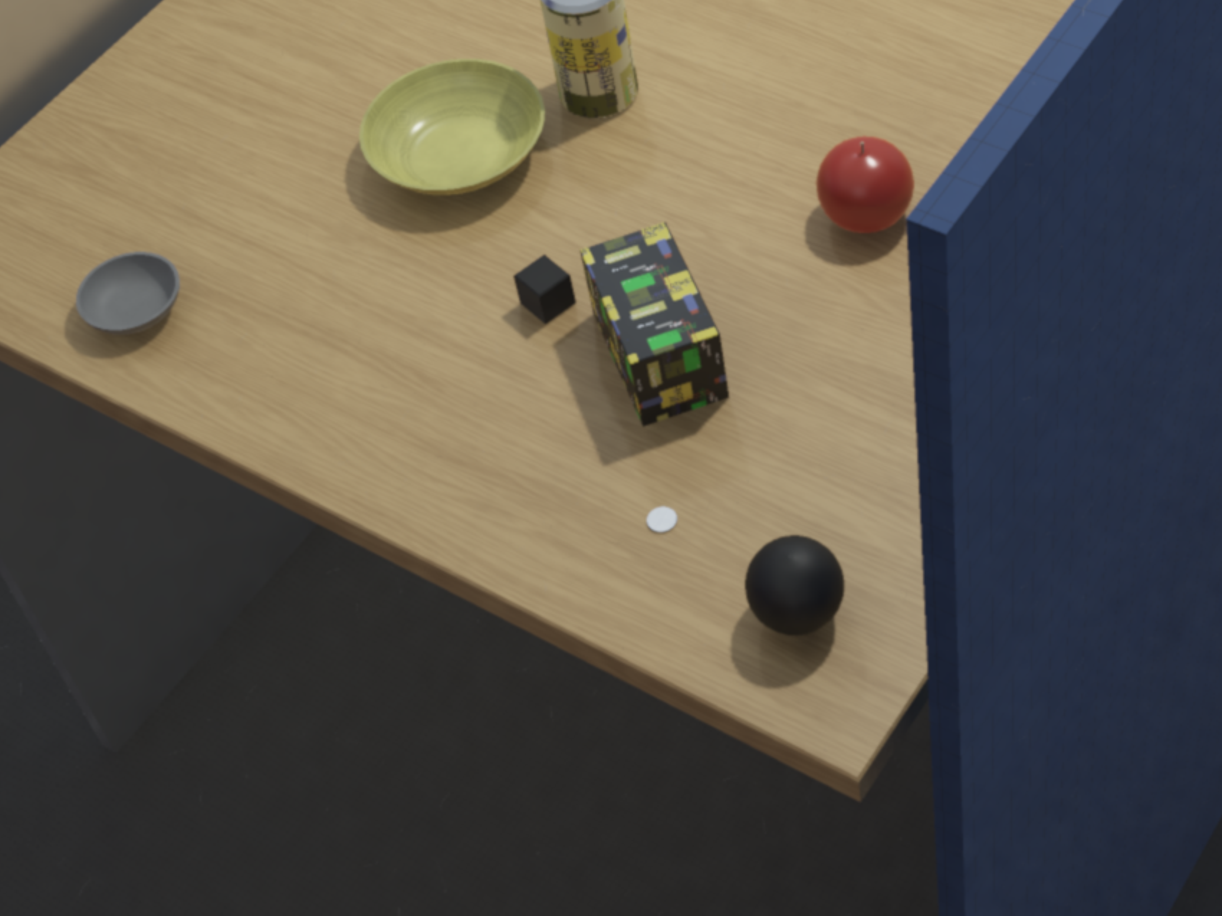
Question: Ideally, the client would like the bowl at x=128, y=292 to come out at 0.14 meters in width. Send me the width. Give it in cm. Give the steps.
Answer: Distance ~ 177.1 cm
Endpoints: (78, 293), (177, 293)
Apparent size = 177 - 78 = 99 px
Focal length ~ 2260 px
Actual size = distance * apparent size / focal length = 177.1 * 99 / 2260 = 7.8 cm
